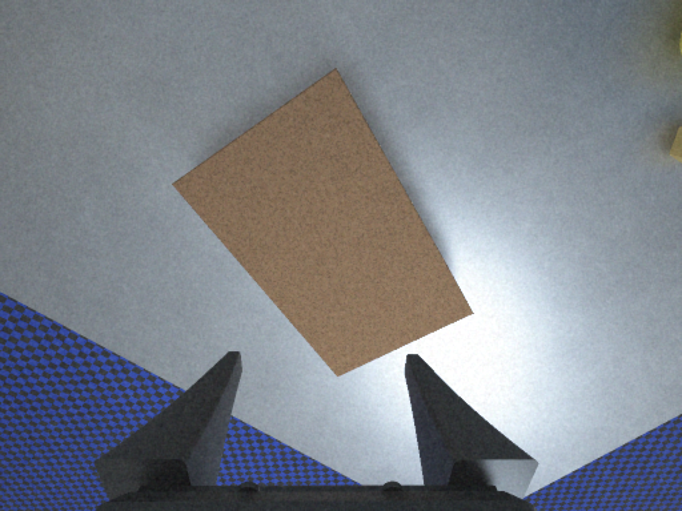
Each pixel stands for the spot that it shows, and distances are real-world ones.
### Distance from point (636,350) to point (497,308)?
0.149m

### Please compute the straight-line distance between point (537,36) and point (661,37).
0.078m

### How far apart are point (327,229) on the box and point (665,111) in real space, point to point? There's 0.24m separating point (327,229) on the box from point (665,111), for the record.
0.24m

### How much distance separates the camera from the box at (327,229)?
0.236m

